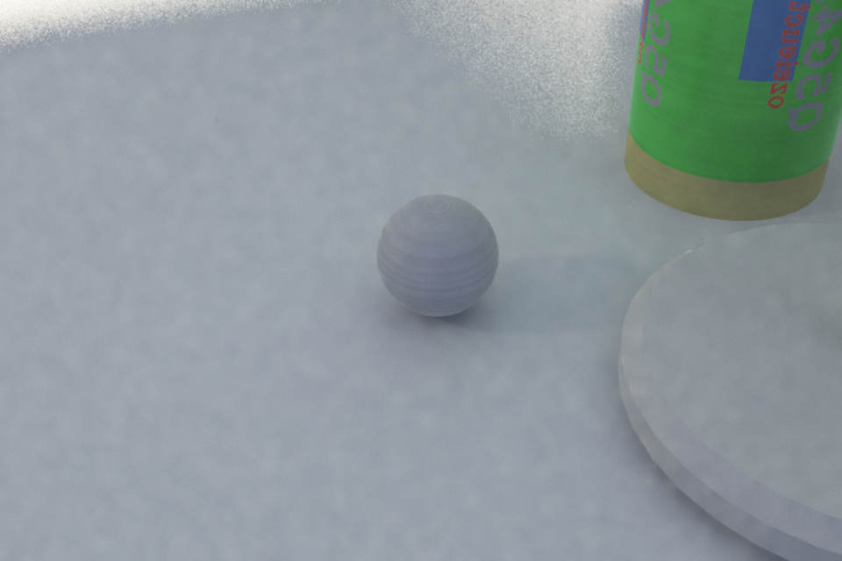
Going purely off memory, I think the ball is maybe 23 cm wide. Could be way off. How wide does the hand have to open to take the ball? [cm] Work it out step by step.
Distance ~ 27.3 cm
Endpoints: (394, 212), (481, 298)
Span in the image = sqrt((481 - 394)**2 + (298 - 212)**2) = 122 px
Focal length ~ 960 px
True span = distance * span in the image / focal length = 27.3 * 122 / 960 = 3.5 cm
